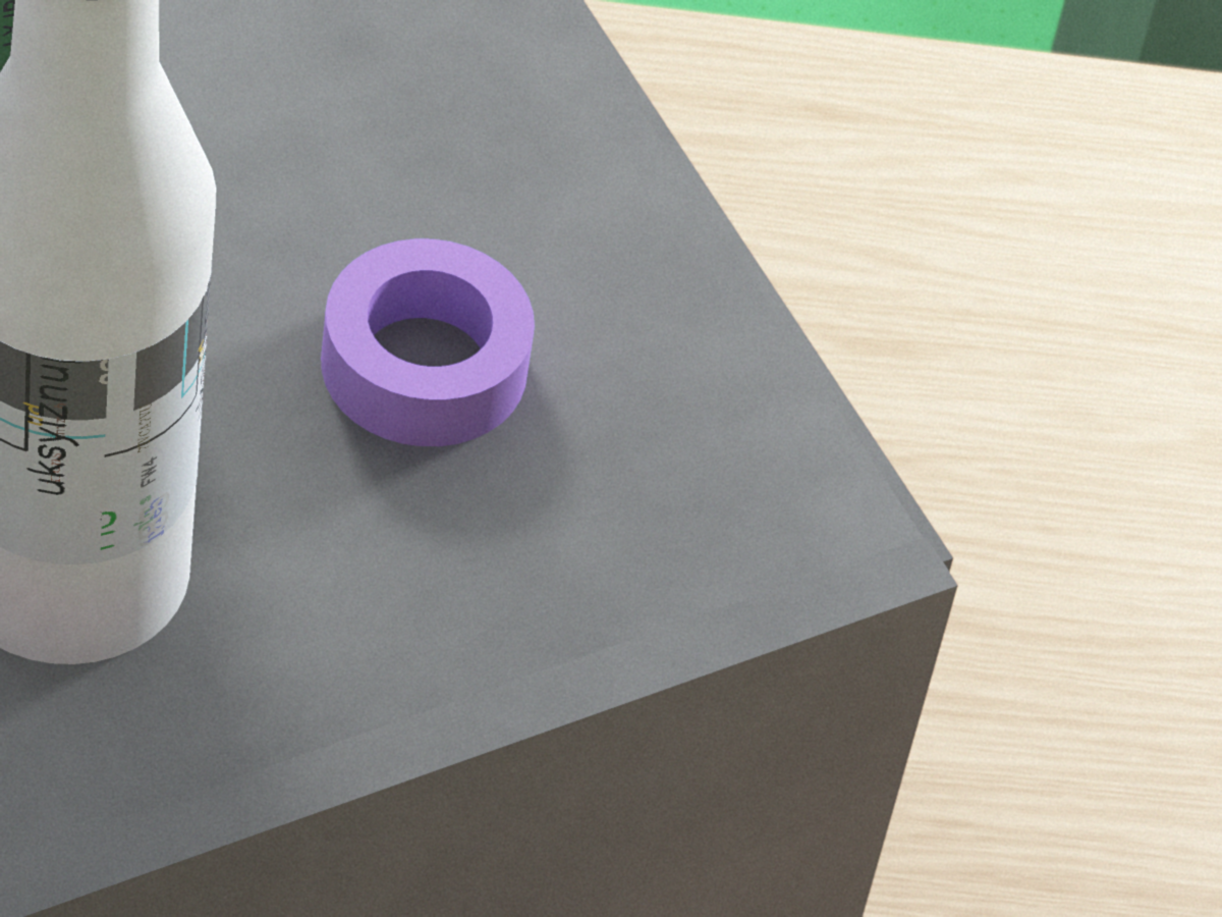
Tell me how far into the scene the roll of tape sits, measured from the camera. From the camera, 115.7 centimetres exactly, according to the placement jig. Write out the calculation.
Distance ≈ 115.7 cm (given)
No estimate is needed, so the answer is 115.7 cm.
